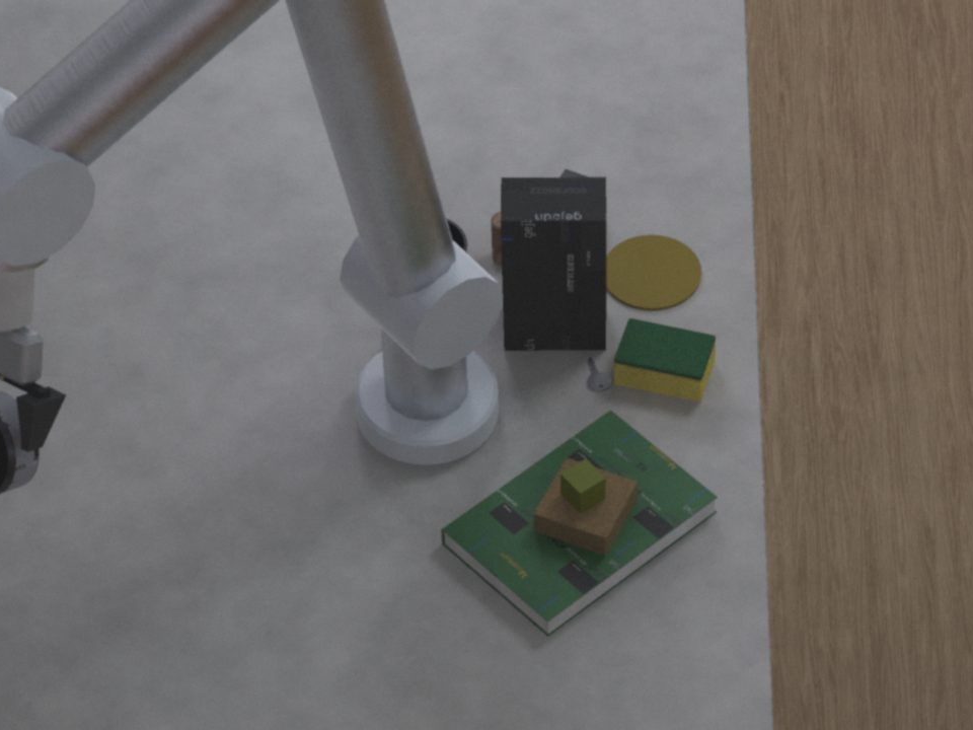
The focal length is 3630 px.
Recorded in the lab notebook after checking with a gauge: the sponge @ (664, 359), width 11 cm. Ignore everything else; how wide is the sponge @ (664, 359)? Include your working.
Real size = 11.0 cm (as stated)
Answer: 11.0 cm
